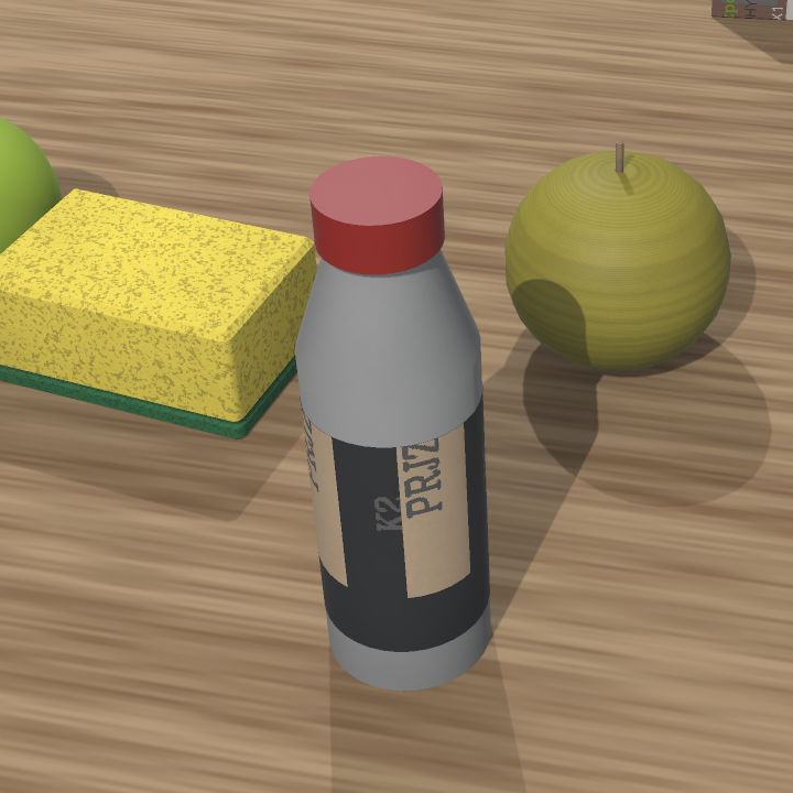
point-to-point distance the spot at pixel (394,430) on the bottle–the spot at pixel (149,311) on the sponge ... 15.4 cm
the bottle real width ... 4.3 cm
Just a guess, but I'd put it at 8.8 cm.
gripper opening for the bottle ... 4.3 cm
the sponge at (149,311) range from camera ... 52.8 cm
